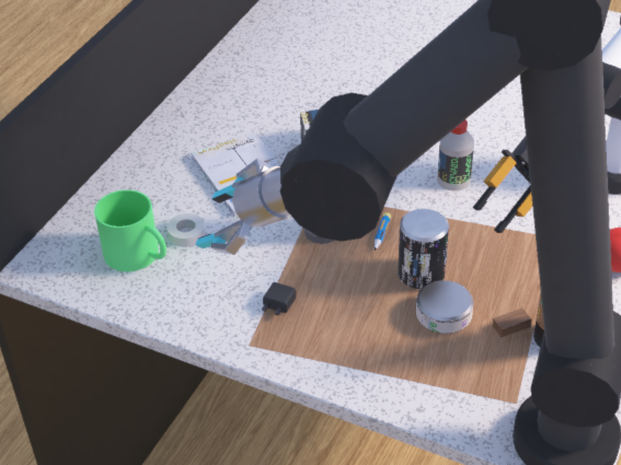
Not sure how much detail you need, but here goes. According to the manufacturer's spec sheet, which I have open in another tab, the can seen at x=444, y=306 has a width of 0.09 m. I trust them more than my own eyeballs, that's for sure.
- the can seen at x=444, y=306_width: 0.09 m
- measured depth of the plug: 1.93 m
